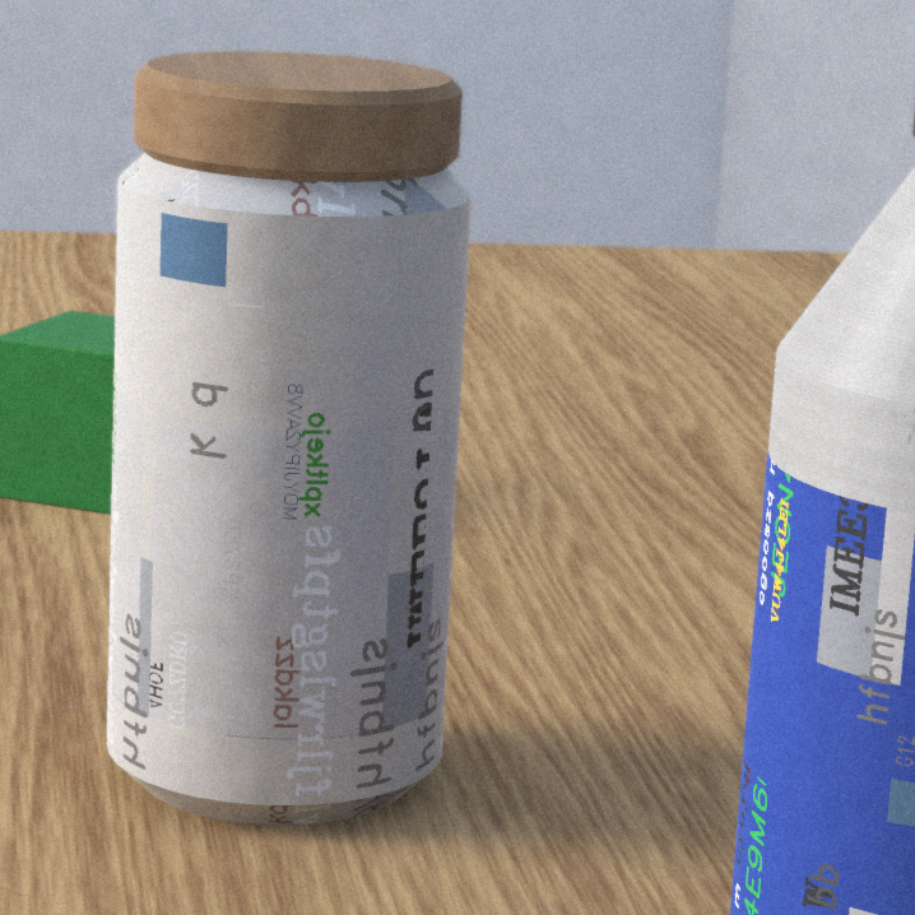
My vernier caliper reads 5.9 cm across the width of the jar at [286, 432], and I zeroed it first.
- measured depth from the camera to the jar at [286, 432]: 48.3 cm
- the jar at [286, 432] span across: 5.9 cm
